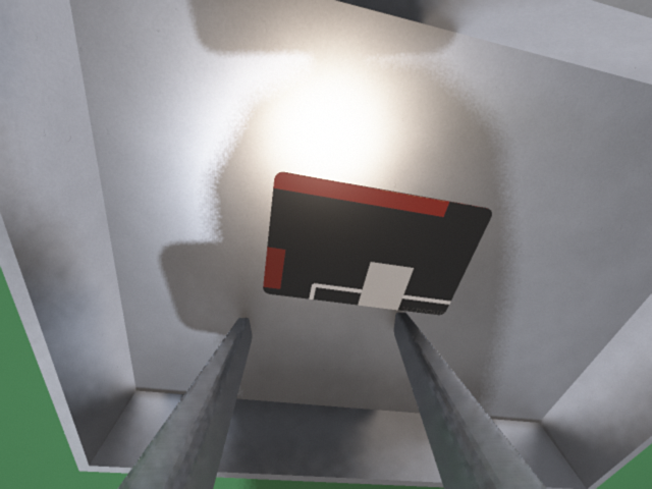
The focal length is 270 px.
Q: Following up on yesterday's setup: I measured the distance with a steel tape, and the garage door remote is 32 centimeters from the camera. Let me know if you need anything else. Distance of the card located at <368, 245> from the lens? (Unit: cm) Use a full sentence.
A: Seen from the camera, the card located at <368, 245> lies at a depth of 11 centimeters.
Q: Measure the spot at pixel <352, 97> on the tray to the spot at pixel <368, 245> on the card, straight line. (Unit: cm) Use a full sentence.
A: The spot at pixel <352, 97> on the tray and the spot at pixel <368, 245> on the card are 5 centimeters apart.
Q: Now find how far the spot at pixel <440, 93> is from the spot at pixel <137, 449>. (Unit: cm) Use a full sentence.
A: From the spot at pixel <137, 449> to the spot at pixel <440, 93> it is 19 centimeters.
